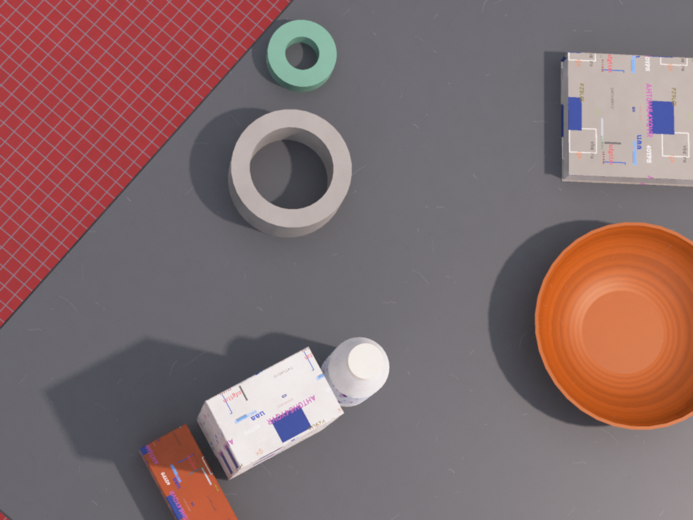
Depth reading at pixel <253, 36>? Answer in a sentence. The distance between the lens and pixel <253, 36> is 2.61 metres.
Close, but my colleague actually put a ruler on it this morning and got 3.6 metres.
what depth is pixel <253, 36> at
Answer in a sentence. The camera sees pixel <253, 36> at a depth of 3.6 metres.
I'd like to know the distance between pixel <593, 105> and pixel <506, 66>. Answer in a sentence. The Euclidean distance from pixel <593, 105> to pixel <506, 66> measures 0.13 metres.
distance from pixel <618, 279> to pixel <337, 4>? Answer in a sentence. The straight-line distance between pixel <618, 279> and pixel <337, 4> is 0.51 metres.
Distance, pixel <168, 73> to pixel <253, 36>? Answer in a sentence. The 3D distance between pixel <168, 73> and pixel <253, 36> comes to 0.18 metres.
